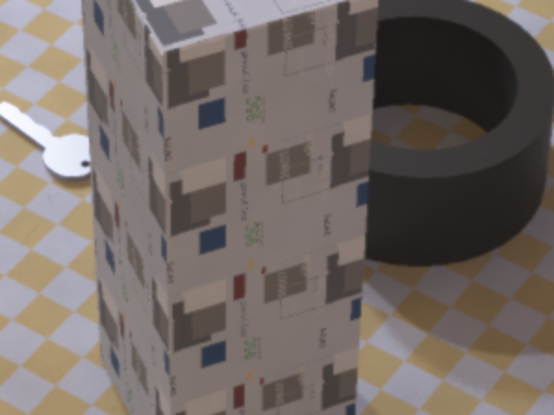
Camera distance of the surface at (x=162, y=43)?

Roughly 73 centimetres.

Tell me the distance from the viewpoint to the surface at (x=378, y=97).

Roughly 102 centimetres.

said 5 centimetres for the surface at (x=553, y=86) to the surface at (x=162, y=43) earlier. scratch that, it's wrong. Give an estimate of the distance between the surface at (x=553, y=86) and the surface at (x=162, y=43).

Roughly 27 centimetres.

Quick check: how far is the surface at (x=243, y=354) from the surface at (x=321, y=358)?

Roughly 3 centimetres.

